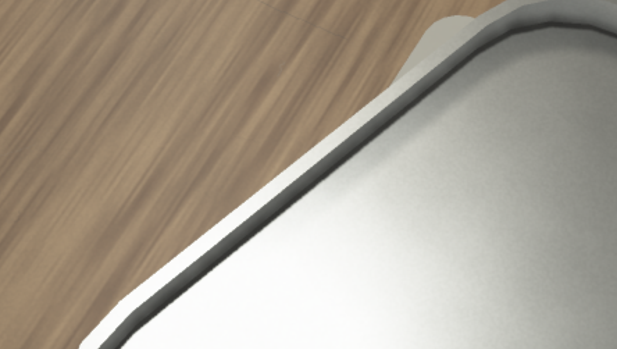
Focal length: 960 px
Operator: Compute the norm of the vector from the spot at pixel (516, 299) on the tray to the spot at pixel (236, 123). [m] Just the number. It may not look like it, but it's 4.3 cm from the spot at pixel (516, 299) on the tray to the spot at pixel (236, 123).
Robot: 0.043
